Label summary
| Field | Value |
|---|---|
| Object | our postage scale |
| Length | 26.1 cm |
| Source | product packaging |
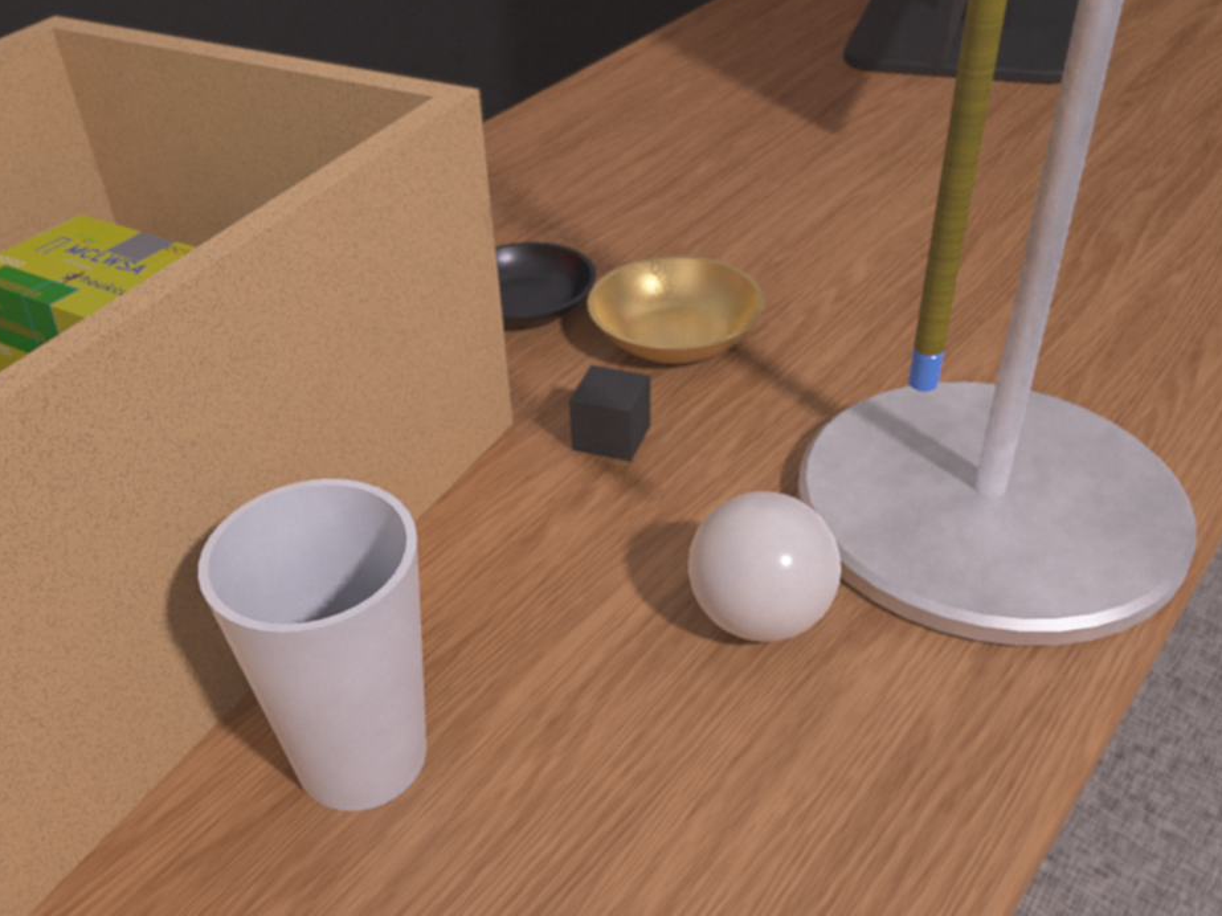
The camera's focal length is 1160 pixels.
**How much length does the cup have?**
roughly 11.3 cm

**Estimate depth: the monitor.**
roughly 93.1 cm

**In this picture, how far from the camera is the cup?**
roughly 34.9 cm

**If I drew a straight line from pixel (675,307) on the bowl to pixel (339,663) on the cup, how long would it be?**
roughly 34.9 cm

